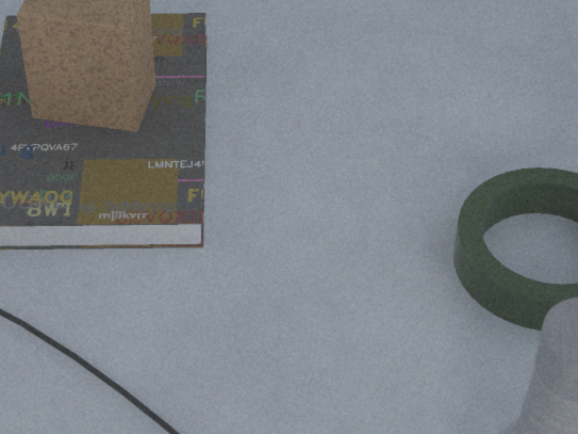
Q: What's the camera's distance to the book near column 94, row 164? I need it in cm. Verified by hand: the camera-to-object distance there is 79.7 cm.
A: 79.7
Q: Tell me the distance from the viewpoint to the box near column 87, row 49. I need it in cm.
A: 77.8
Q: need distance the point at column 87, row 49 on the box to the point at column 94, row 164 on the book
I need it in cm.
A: 6.7
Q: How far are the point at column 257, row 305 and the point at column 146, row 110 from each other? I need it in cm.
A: 15.5
